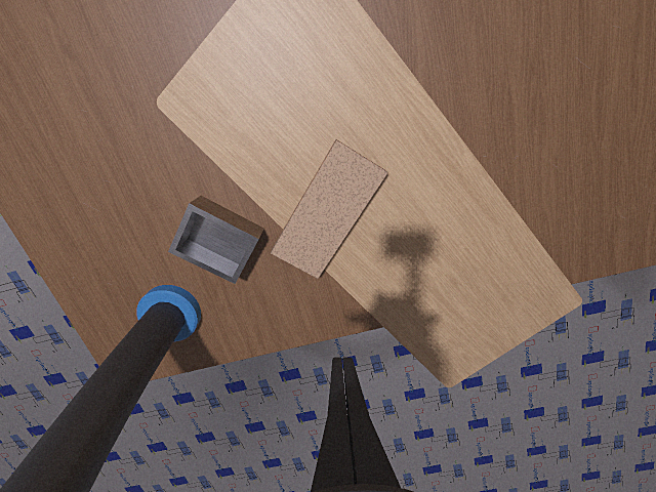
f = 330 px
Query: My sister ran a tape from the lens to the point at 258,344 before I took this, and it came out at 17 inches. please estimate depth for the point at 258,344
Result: 17 inches, going by the figure you gave.
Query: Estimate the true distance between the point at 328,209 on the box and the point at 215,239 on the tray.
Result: I get 5.3 inches.
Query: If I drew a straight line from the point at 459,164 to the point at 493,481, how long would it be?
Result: I get 70.1 inches.
